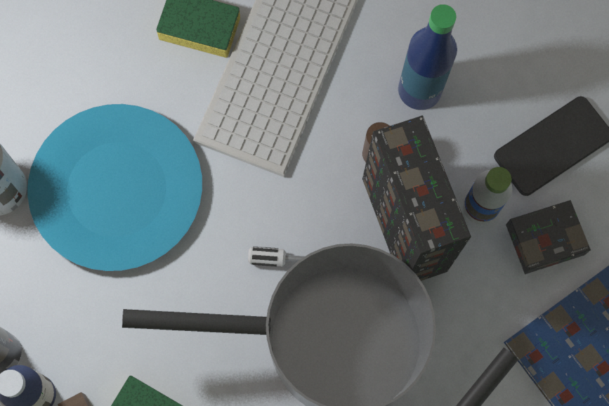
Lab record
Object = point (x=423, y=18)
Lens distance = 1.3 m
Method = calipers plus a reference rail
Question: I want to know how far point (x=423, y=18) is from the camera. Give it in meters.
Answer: 1.3

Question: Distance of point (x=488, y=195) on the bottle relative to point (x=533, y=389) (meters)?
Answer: 0.2

